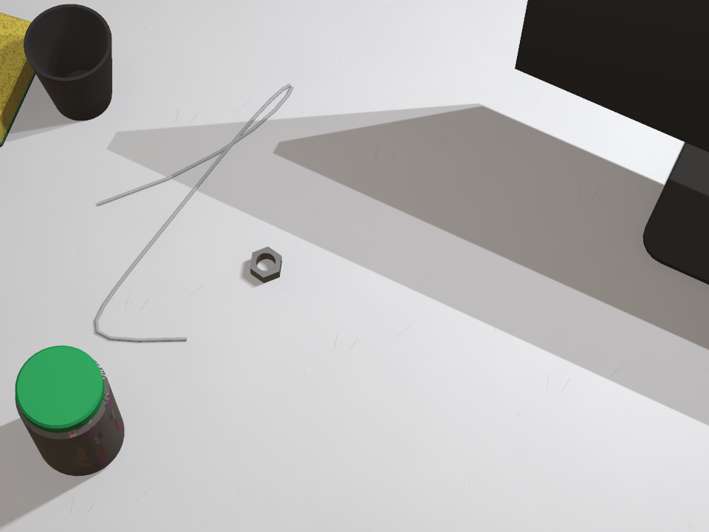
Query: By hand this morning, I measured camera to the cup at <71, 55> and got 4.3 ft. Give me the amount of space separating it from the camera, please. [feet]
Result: 4.3
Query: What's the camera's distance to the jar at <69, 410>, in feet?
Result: 3.7
